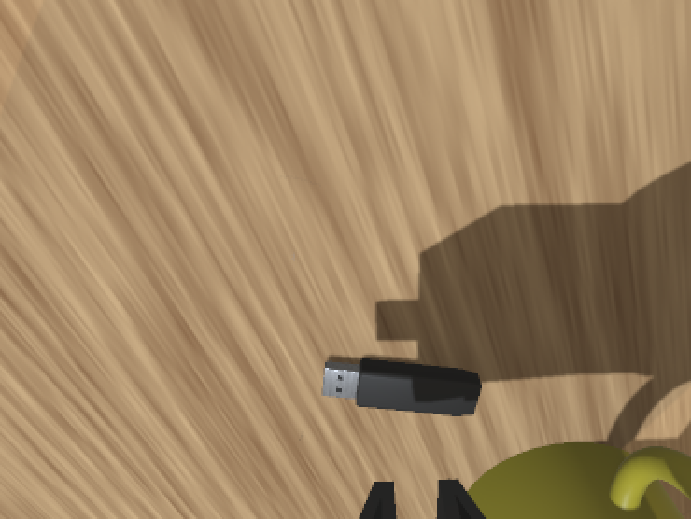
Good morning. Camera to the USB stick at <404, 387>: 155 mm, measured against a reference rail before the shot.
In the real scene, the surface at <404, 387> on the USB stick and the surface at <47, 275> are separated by 121 mm, point to point.
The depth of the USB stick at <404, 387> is 155 mm.
